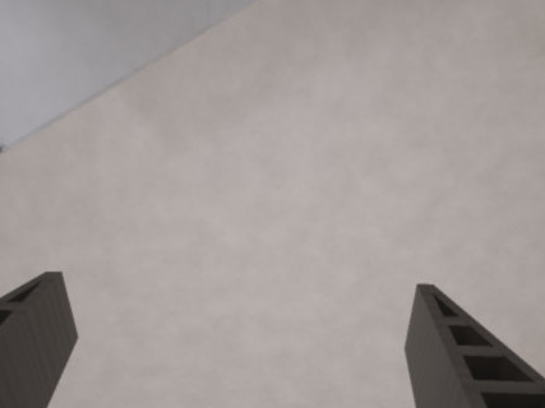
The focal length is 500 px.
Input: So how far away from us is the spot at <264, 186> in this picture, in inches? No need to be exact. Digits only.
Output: 45
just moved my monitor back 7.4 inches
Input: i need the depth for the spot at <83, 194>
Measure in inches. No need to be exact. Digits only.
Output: 45
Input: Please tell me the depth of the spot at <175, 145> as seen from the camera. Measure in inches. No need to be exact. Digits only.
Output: 44
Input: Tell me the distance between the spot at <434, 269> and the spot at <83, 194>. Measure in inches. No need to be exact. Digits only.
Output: 34
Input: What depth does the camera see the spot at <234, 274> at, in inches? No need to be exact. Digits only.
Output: 48
